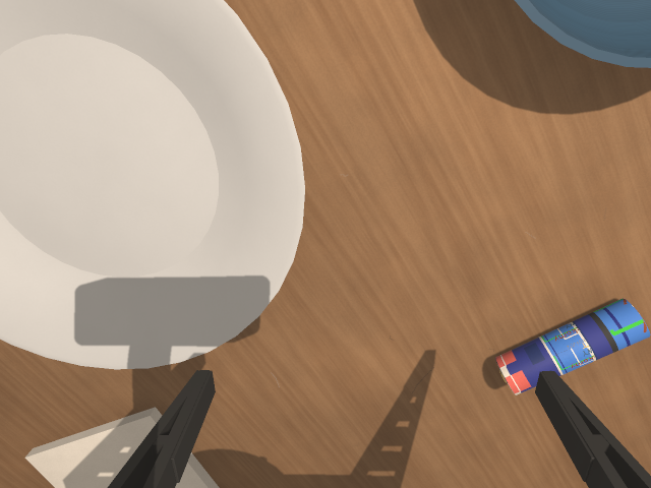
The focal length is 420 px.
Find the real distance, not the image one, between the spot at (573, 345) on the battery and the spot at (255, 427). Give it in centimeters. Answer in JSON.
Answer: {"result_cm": 18.4}
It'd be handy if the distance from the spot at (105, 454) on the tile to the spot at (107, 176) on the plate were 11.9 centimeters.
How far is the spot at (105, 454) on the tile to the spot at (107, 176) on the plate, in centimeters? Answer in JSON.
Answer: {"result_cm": 17.7}
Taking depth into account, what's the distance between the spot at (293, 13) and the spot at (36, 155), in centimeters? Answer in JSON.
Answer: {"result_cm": 12.9}
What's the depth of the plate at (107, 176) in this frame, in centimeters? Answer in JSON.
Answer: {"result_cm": 20}
